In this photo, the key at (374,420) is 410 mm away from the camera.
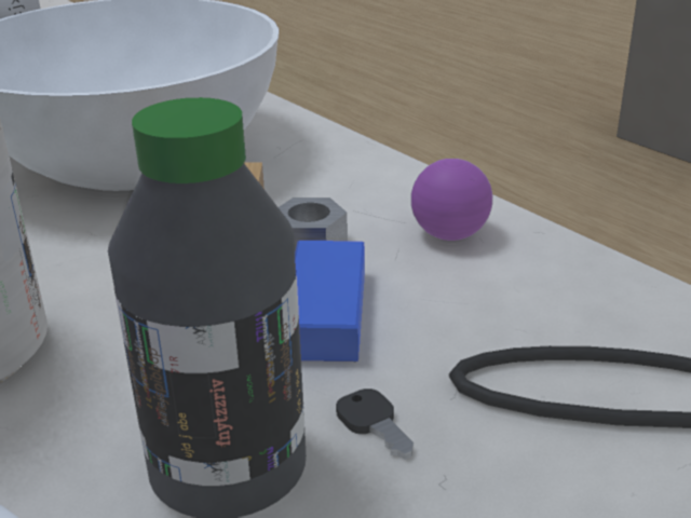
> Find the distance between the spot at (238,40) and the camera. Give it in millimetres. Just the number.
710
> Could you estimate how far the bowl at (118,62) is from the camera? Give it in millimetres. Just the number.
740
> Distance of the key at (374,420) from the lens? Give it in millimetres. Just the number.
410
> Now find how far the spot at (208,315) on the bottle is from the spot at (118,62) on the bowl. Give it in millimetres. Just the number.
486
